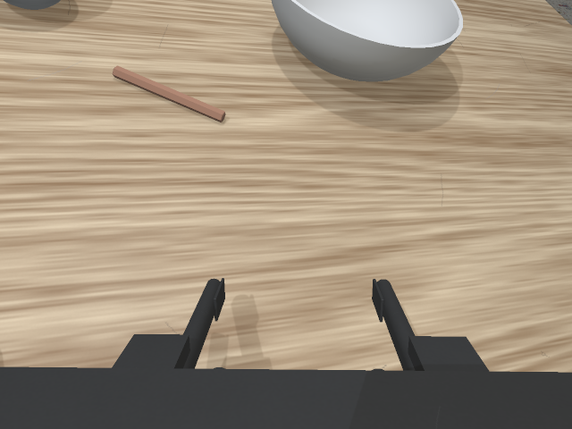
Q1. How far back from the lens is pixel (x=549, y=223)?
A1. 28.4 centimeters

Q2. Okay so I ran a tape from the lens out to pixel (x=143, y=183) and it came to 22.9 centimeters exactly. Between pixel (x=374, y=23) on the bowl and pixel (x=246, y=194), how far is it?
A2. 22.2 centimeters

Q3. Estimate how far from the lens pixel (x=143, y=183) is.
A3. 22.9 centimeters

